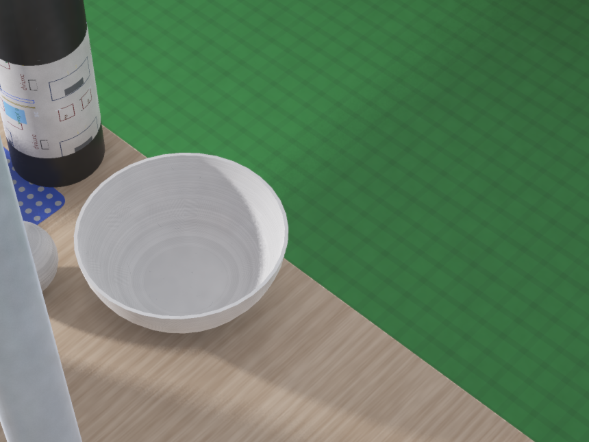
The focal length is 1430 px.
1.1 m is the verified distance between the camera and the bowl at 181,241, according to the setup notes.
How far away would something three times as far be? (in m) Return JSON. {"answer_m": 3.3}
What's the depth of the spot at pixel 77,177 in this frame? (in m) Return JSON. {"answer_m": 1.14}
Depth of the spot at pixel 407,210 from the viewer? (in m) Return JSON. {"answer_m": 2.07}
